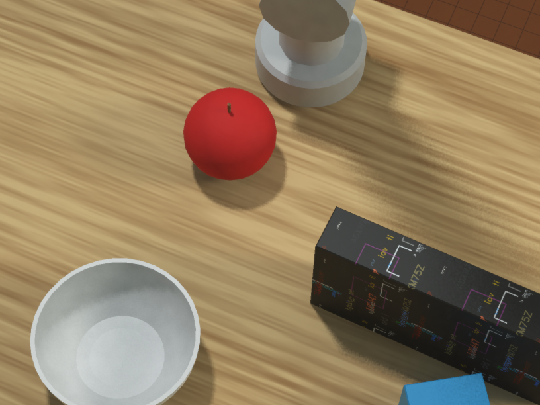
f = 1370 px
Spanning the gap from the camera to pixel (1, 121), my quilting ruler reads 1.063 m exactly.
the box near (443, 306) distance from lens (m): 0.897
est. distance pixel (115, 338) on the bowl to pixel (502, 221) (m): 0.299
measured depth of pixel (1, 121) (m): 1.063
